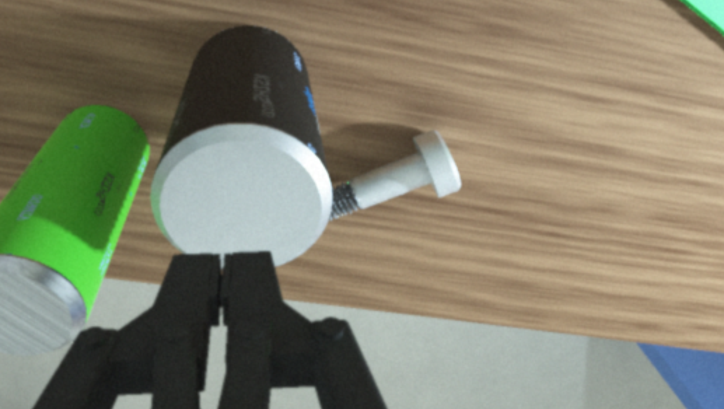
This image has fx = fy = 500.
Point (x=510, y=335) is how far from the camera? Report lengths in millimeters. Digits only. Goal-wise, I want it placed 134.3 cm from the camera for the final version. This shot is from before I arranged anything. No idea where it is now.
1511

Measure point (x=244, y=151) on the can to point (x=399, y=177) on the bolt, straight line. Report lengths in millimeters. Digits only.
146

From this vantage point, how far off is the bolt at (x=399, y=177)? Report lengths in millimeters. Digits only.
296

